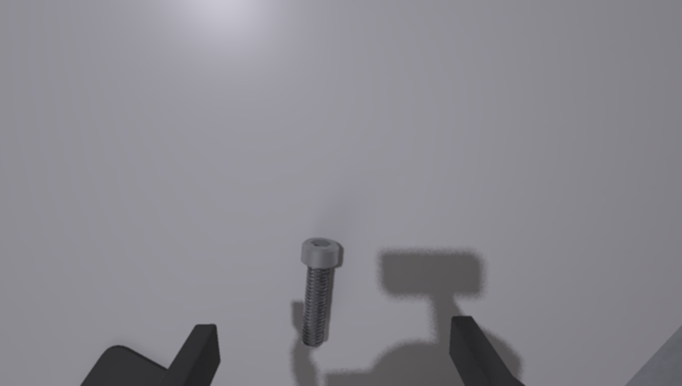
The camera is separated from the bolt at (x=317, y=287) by 0.225 m.
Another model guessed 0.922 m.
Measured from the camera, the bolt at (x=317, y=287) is 0.225 m away.
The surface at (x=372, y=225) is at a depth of 0.239 m.
